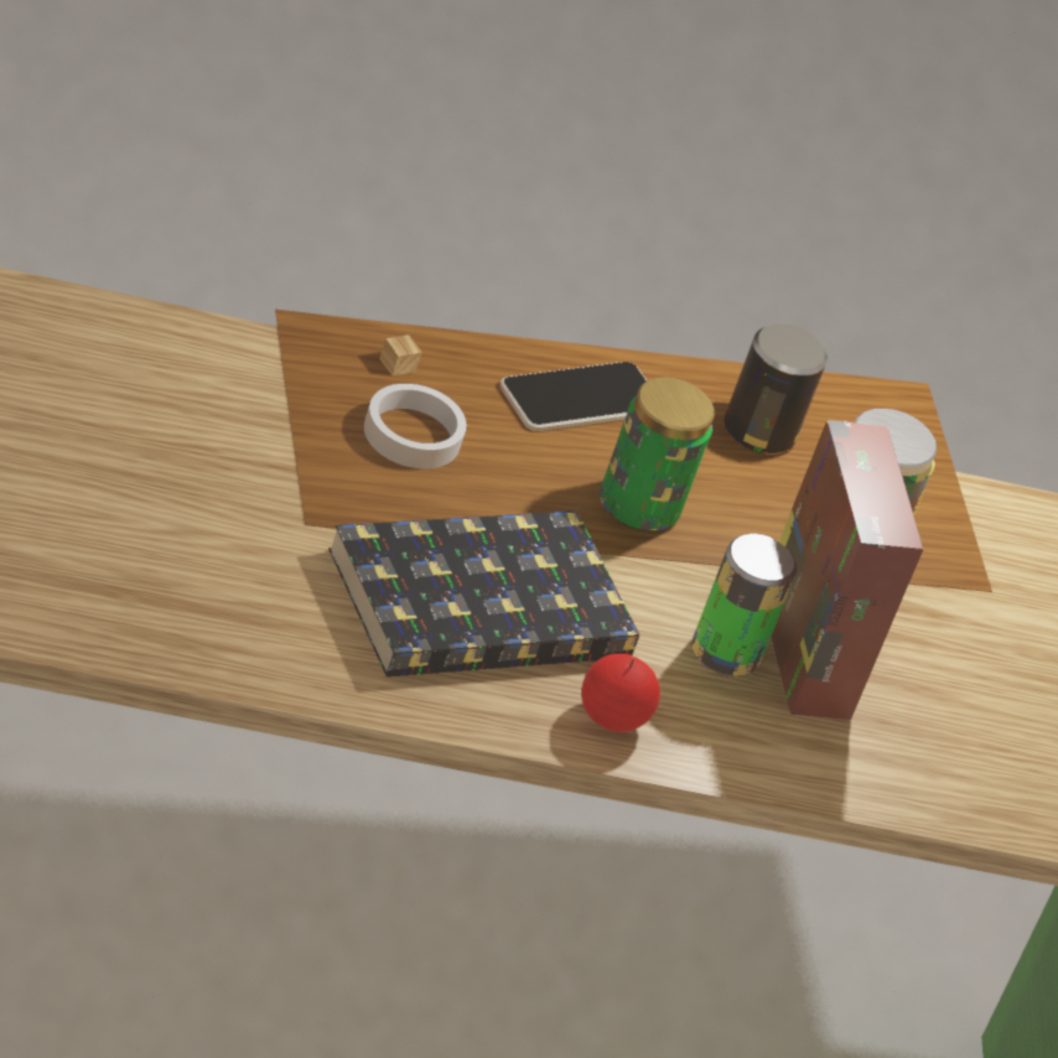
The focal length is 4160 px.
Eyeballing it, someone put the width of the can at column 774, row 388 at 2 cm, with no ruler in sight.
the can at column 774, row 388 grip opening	7 cm.
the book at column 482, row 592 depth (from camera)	371 cm.
